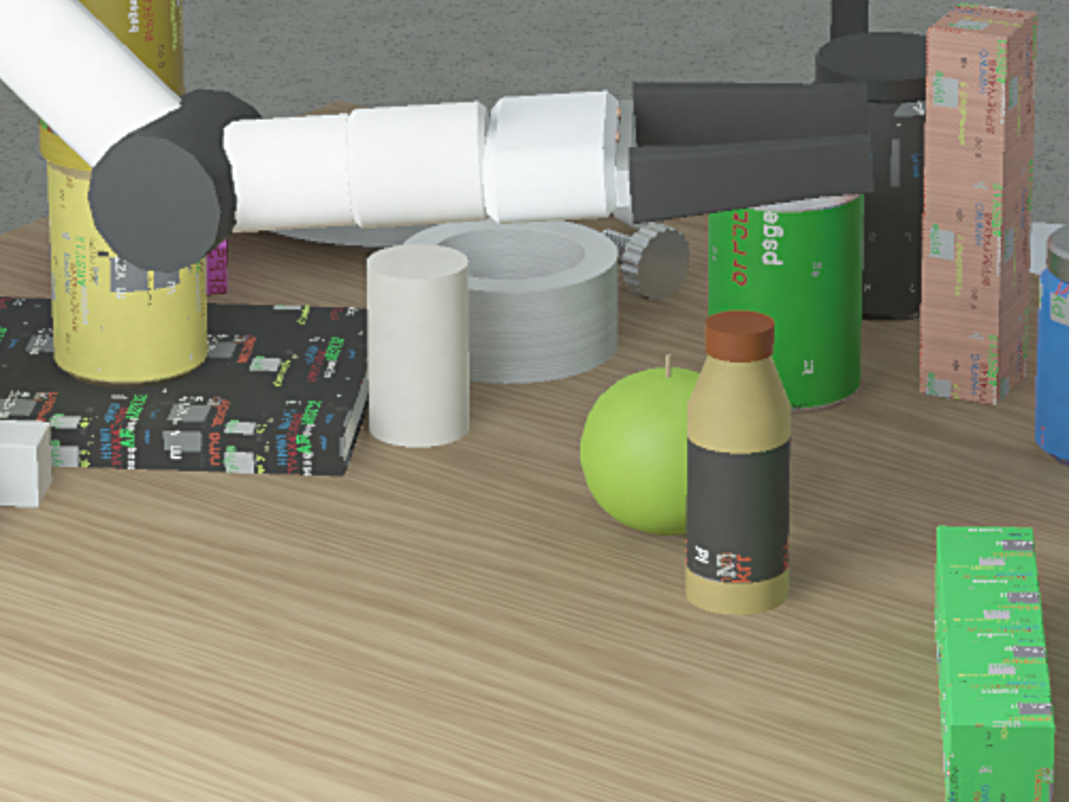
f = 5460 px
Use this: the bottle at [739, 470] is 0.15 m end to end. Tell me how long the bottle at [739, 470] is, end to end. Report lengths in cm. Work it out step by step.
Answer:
Physical size = 15.0 cm (as stated)
So the length is 15.0 cm.
